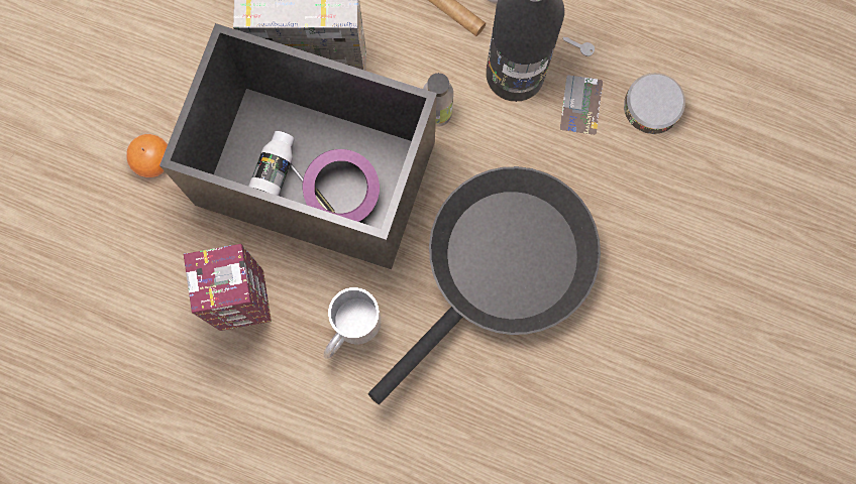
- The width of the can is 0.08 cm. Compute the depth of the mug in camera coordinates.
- Roughly 1.56 m from the viewpoint.
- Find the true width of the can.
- About 0.08 m, going by the photo. Is 0.08 cm a typo?
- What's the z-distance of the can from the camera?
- 1.59 m, roughly.
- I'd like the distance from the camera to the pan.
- Looks like 1.57 m.
